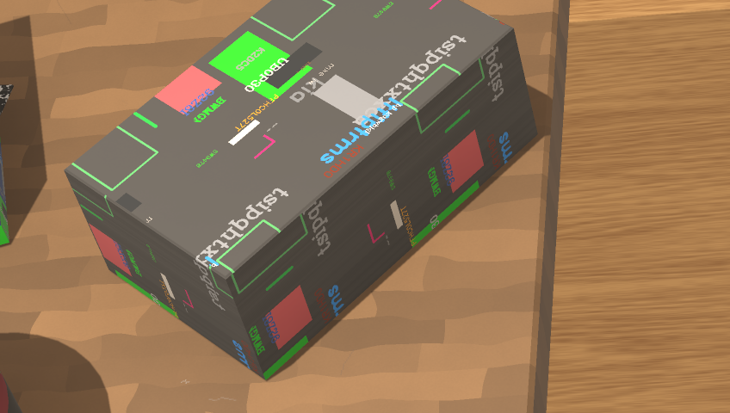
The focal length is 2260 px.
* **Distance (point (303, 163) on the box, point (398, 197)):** 4.3 cm.
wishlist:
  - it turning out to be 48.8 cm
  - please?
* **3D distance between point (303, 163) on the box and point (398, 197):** 4.3 cm.
